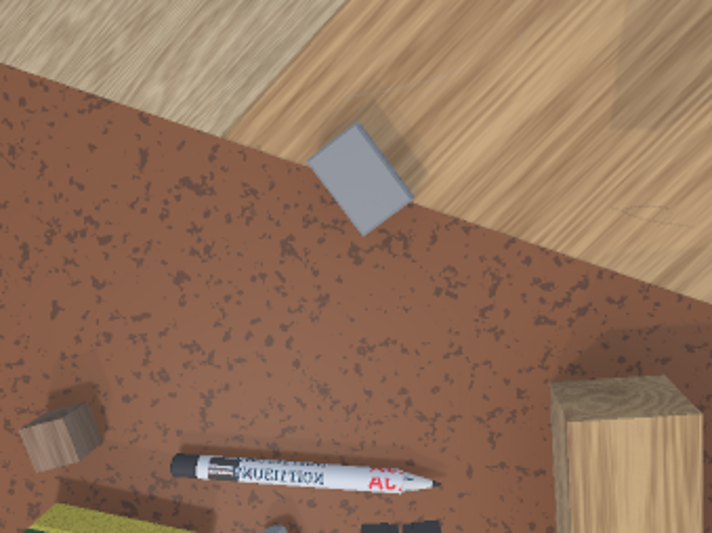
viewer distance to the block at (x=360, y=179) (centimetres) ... 25.4
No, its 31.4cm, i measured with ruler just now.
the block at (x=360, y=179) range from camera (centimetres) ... 31.4
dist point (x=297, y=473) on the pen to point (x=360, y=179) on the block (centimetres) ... 15.1
